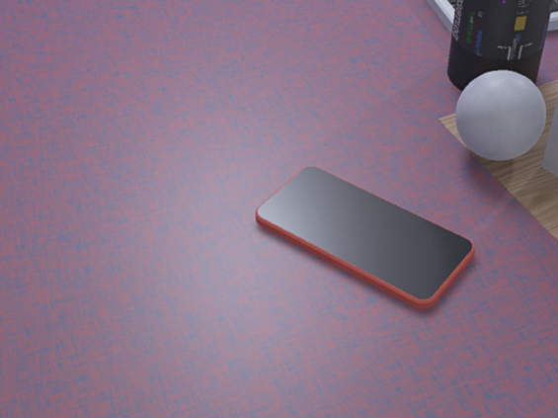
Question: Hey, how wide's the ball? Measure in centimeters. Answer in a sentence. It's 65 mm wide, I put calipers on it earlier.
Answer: The answer is 6.5 cm.

